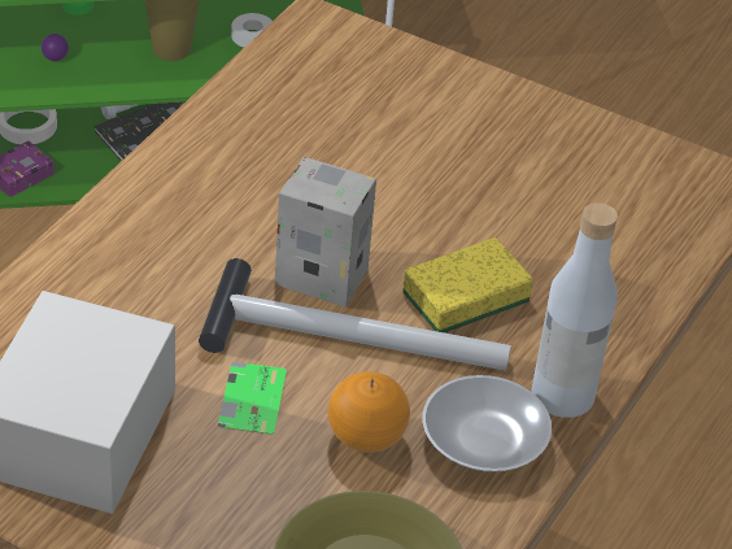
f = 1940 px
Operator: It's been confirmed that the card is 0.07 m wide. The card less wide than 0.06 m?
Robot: No.
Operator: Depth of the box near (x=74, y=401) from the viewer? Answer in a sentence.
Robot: It's 2.31 m away.
